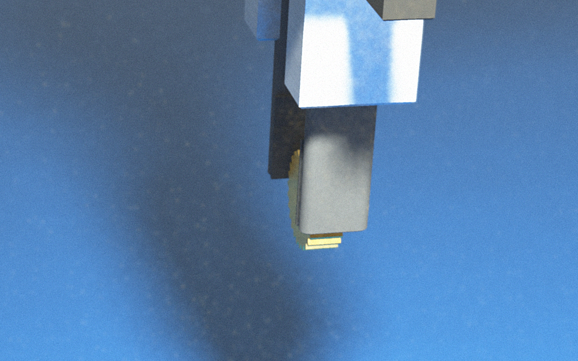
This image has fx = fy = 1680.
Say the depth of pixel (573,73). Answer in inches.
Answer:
43
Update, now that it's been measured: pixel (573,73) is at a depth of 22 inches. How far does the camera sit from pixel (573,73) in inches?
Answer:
22
